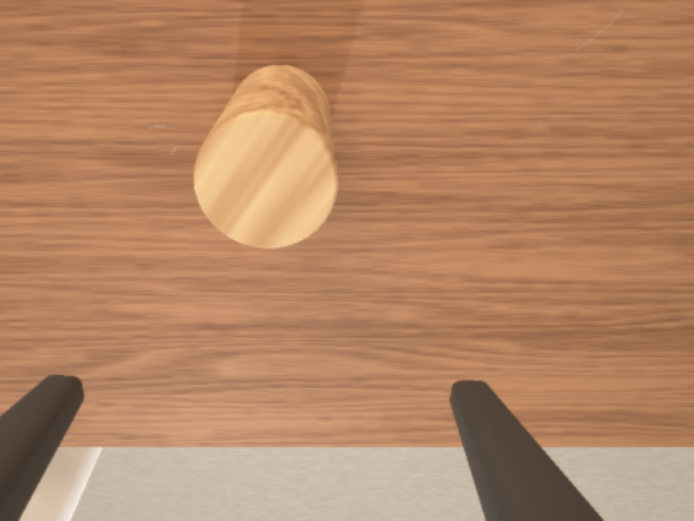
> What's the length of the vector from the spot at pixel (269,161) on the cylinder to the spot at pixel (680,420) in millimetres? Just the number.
319
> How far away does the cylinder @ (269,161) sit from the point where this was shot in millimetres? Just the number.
167
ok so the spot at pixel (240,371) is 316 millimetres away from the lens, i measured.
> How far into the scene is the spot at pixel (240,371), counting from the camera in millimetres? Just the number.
316
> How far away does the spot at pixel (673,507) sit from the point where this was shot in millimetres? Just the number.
1697
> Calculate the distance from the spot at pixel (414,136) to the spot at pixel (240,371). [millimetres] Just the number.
164
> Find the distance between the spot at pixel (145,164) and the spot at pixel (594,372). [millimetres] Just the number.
274
